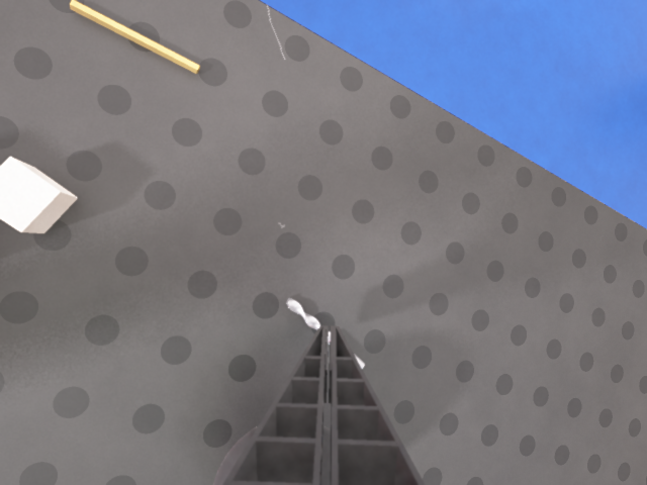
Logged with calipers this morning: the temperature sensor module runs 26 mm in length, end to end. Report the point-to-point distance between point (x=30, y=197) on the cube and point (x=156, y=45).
The 3D distance between point (x=30, y=197) on the cube and point (x=156, y=45) comes to 87 mm.
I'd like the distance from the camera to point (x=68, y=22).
Point (x=68, y=22) is at a depth of 159 mm.
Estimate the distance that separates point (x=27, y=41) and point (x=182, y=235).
Going straight from point (x=27, y=41) to point (x=182, y=235) covers 104 mm.
